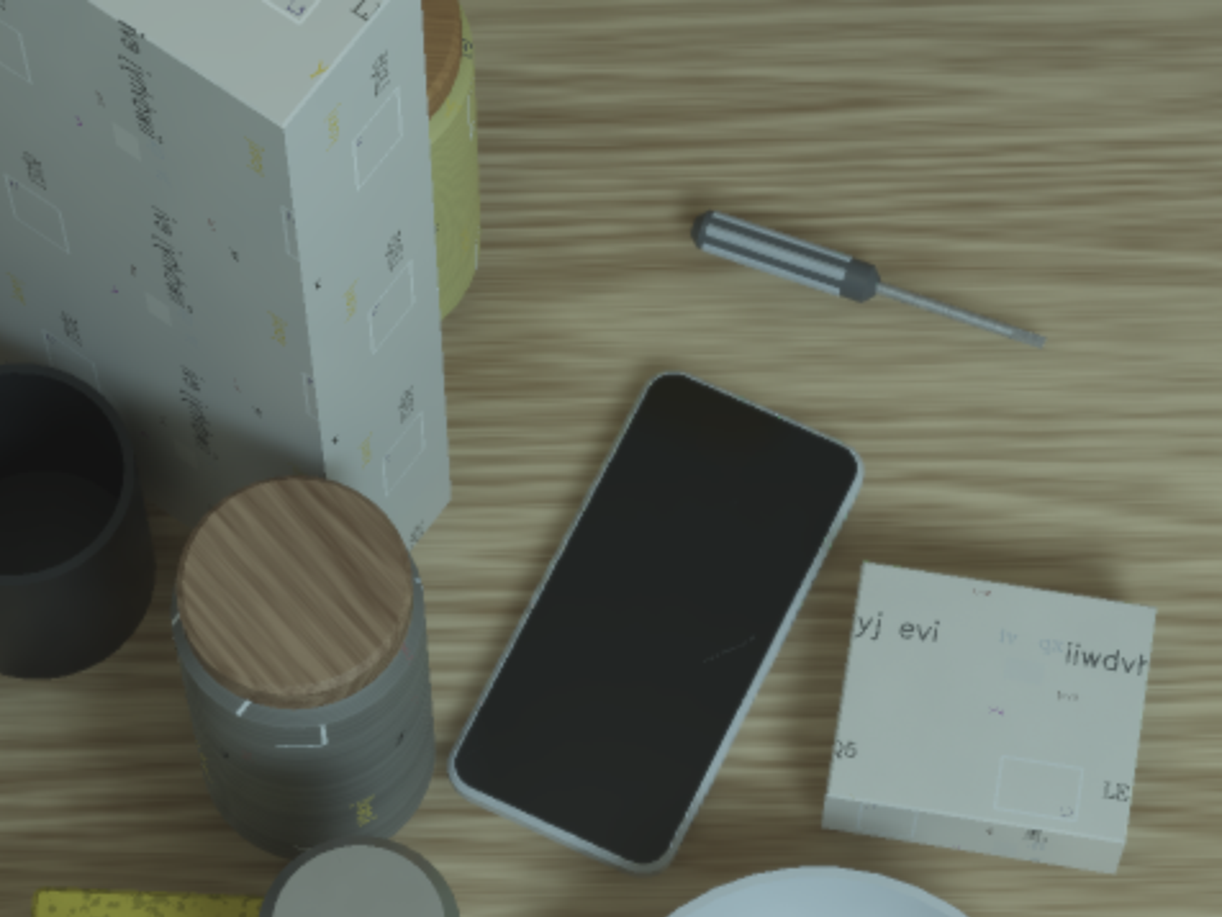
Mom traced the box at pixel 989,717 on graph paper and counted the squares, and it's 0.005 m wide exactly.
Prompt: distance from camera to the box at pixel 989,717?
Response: 1.38 m

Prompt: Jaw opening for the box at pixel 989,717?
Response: 0.005 m can't be right. It looks like about 0.08 m.

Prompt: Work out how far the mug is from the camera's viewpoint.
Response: 1.43 m

